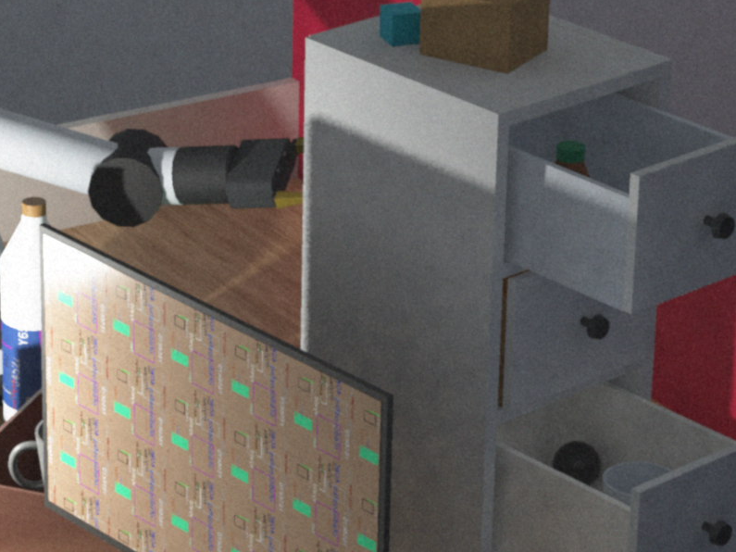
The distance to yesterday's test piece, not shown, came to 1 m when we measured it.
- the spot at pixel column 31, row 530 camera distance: 3.8 m
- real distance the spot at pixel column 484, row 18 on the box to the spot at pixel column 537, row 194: 0.21 m
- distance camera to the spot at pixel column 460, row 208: 3.4 m
